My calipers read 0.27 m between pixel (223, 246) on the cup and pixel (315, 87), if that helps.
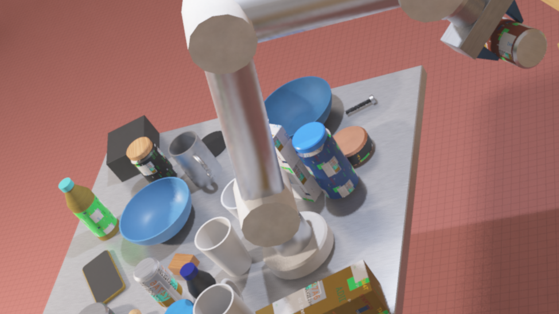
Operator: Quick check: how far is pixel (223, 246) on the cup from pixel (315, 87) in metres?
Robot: 0.27
